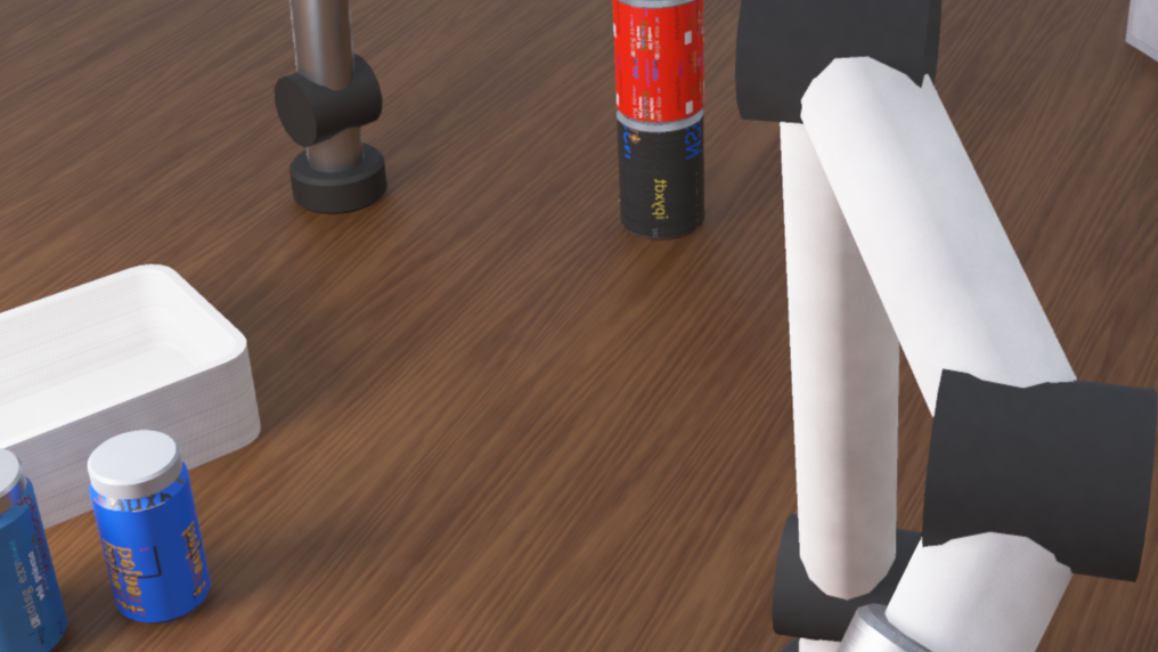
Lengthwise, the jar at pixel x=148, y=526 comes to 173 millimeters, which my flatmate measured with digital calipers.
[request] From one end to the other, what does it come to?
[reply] 173 millimeters.
